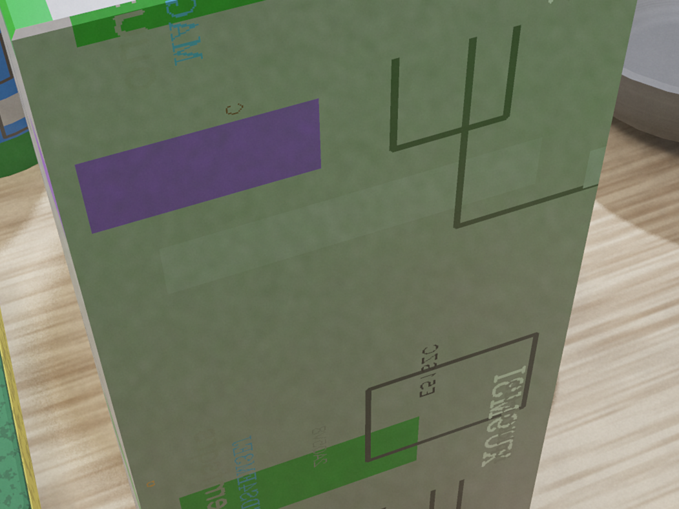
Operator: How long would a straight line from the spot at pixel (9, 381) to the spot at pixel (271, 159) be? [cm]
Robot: 17.9
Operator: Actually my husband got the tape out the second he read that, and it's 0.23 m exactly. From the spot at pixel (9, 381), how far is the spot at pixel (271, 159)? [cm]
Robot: 23
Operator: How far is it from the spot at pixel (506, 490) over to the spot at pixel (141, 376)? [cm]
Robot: 14.2
